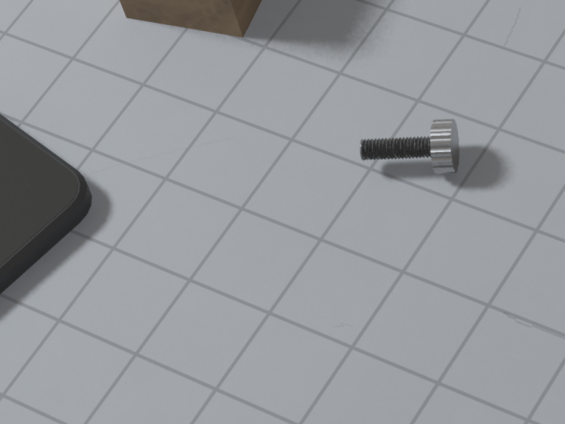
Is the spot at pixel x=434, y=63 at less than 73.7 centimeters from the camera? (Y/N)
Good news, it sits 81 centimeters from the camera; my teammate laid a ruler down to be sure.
N

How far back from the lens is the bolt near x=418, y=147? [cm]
77.3 centimeters

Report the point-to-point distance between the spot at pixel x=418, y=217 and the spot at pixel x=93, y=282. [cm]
11.6 centimeters

